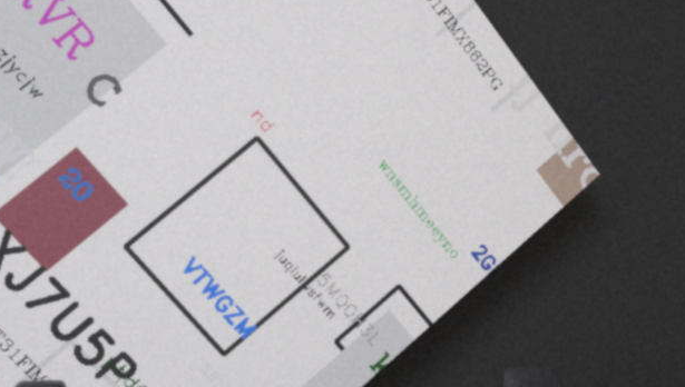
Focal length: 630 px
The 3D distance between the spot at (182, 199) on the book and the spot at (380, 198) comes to 0.054 metres.
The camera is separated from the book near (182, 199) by 0.165 metres.
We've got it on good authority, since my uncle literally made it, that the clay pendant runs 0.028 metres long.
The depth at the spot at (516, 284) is 0.208 metres.
